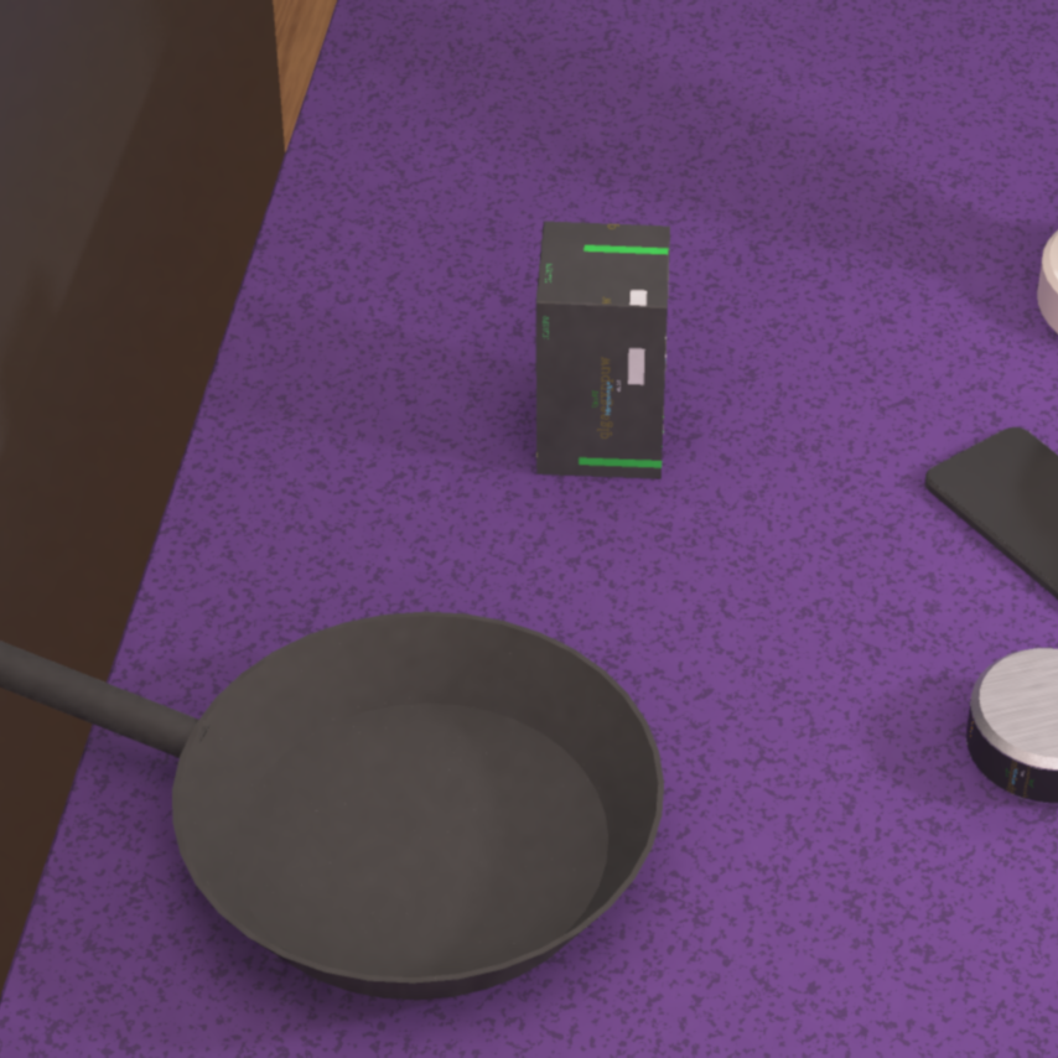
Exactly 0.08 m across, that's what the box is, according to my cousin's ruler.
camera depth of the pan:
1.66 m.
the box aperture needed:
0.08 m.
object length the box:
0.16 m.
